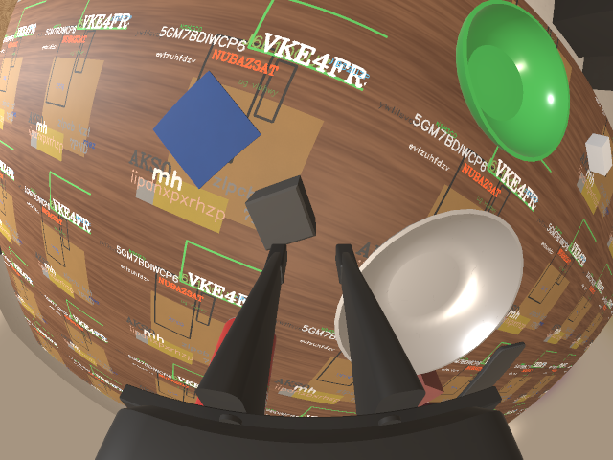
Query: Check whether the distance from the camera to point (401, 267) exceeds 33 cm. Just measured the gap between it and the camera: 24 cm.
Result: No.
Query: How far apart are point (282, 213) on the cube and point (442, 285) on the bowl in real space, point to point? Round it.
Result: 20 cm.
